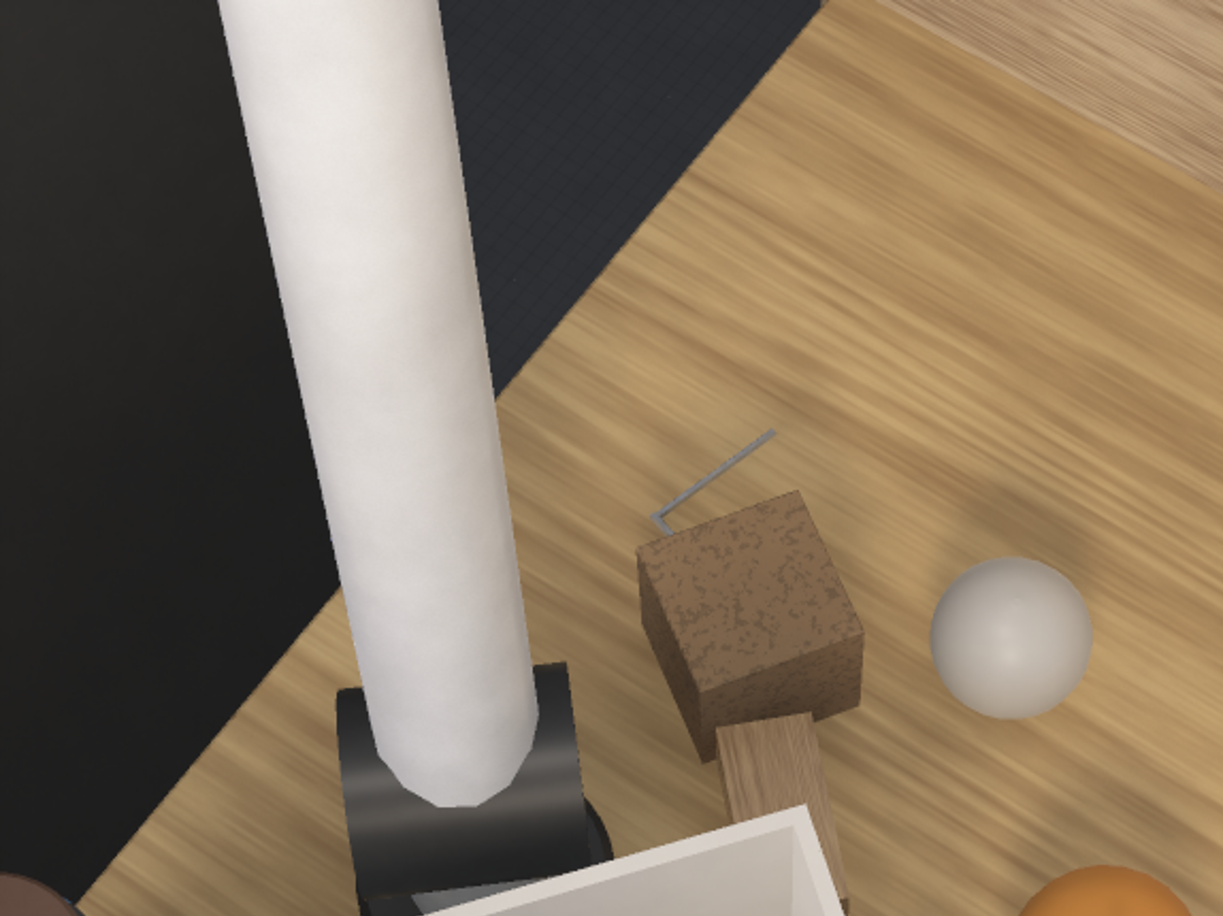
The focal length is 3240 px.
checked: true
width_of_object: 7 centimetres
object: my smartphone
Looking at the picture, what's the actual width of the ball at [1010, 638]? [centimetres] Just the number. 7
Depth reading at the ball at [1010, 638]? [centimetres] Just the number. 129
